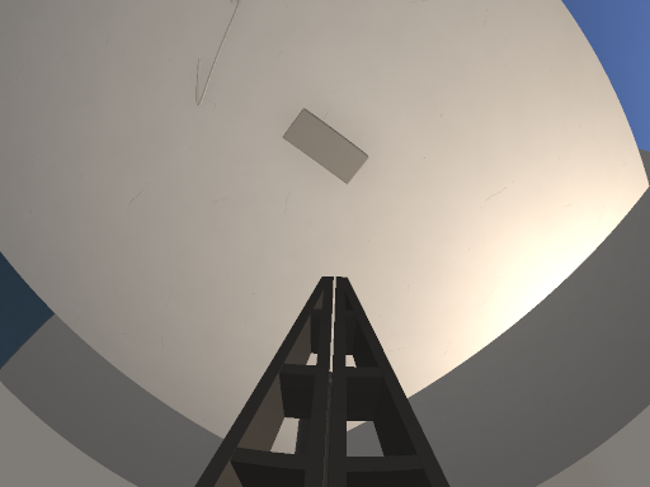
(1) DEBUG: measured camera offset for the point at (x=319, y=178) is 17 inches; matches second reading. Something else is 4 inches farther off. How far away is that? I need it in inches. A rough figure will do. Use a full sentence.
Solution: That would be 21 inches.
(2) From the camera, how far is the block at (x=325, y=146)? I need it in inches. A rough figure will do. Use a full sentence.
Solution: Seen from the camera, the block at (x=325, y=146) lies at a depth of 15 inches.
